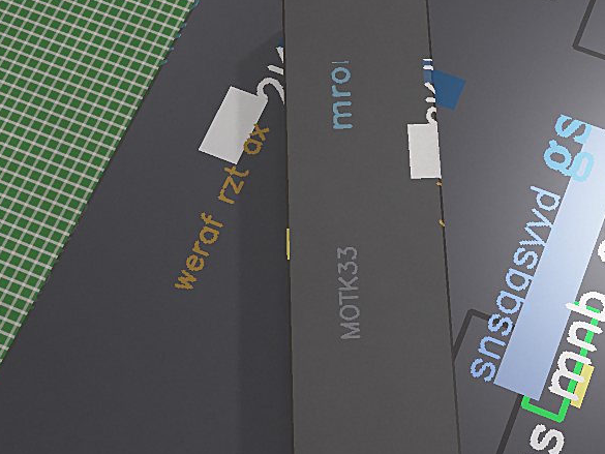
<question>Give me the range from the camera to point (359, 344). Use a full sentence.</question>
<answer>Relative to the camera, point (359, 344) sits at a depth of 11.6 in.</answer>
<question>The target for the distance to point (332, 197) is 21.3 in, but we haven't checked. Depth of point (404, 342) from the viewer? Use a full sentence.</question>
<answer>Along the camera's viewing axis, point (404, 342) is 11.6 in out.</answer>
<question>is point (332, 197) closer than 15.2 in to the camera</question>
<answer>yes</answer>
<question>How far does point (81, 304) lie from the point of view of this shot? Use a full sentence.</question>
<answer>The camera is separated from point (81, 304) by 13.7 in.</answer>
